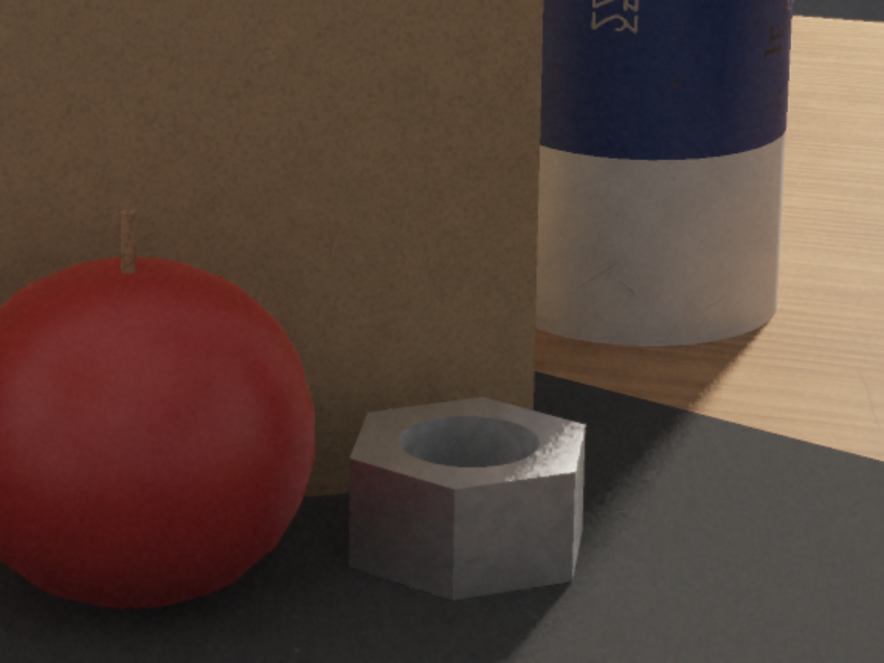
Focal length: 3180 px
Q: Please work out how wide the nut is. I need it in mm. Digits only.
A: 40
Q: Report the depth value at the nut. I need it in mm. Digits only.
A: 531
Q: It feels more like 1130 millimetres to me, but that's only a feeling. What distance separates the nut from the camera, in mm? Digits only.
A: 531
